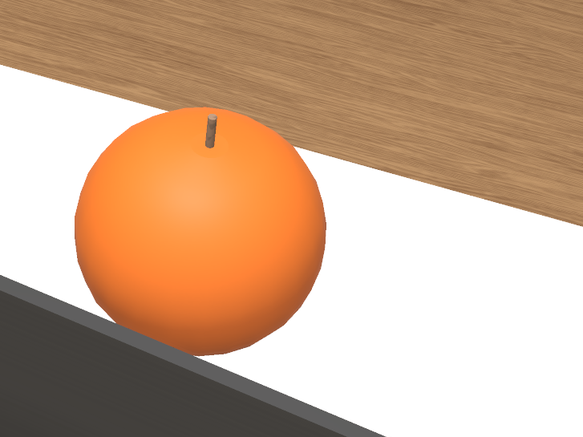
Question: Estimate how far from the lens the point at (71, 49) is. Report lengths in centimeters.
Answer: 154.7 cm

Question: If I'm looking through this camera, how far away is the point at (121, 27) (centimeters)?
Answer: 158.6 cm

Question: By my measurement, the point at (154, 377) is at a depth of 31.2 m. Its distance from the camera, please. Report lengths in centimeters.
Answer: I think there's been a mix-up: it looks like 31.2 cm, not 31.2 m.

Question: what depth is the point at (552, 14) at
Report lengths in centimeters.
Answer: 170.7 cm

